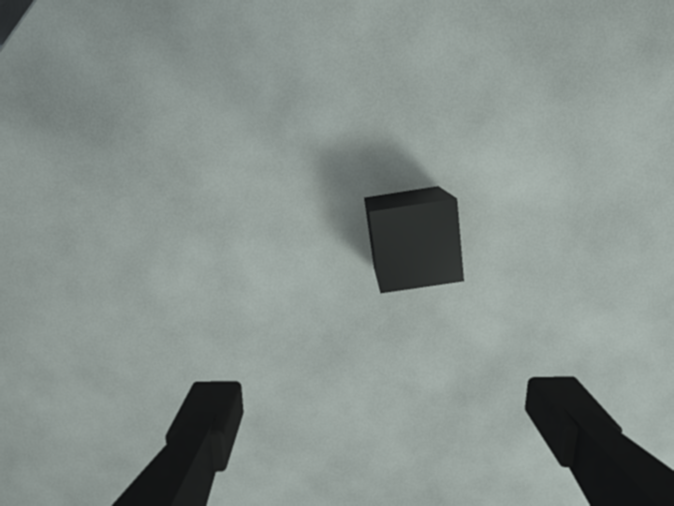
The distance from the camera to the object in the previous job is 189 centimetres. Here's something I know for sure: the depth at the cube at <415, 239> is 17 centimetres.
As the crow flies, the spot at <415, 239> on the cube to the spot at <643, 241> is 11 centimetres.
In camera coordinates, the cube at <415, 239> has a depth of 17 centimetres.
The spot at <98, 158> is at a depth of 19 centimetres.
